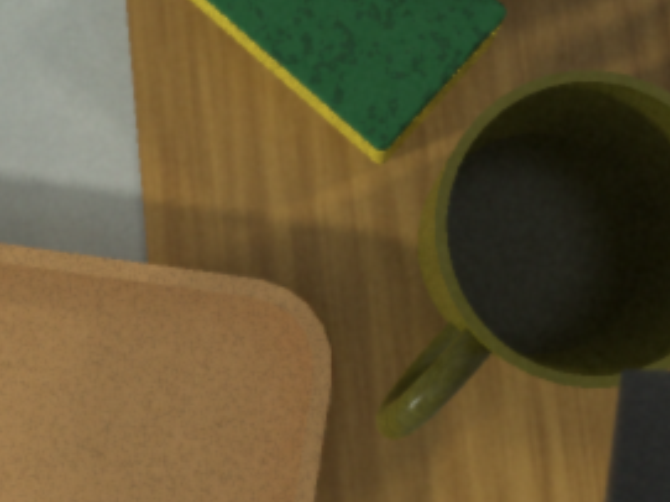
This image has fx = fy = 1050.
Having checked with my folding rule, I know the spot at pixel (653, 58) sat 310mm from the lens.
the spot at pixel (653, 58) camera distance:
310mm
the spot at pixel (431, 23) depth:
278mm
